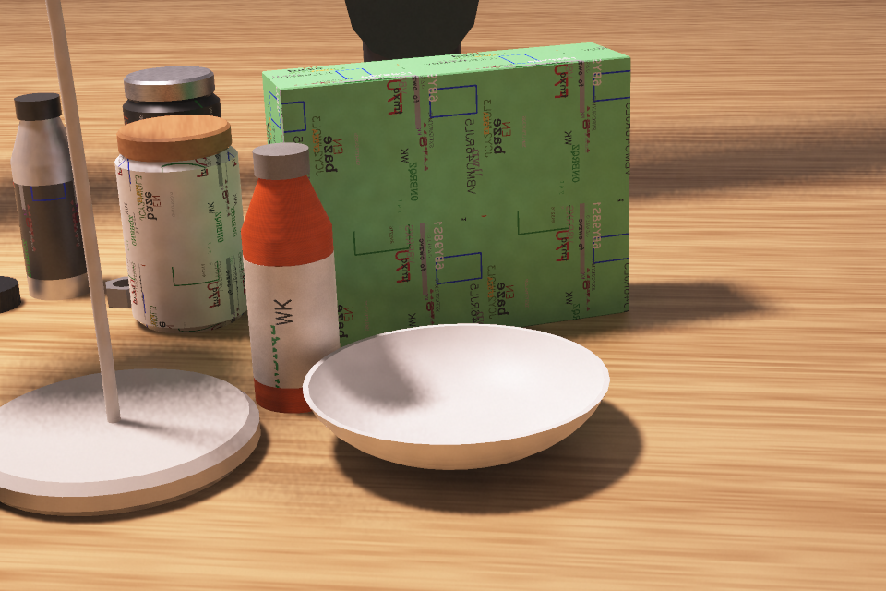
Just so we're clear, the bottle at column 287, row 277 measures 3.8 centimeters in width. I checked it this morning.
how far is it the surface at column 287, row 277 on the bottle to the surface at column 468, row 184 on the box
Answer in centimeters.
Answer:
11.6 centimeters
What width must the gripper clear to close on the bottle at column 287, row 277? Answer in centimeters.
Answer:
3.8 centimeters, going by the figure you gave.
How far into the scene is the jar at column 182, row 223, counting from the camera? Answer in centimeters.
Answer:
It's 67 centimeters away.
